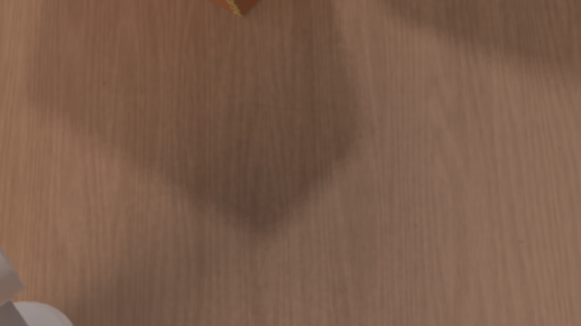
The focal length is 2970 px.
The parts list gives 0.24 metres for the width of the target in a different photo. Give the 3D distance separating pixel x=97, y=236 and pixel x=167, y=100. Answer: Roughly 0.09 metres.
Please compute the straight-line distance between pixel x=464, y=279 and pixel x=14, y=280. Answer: Roughly 0.22 metres.
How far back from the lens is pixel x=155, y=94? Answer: Roughly 1.59 metres.
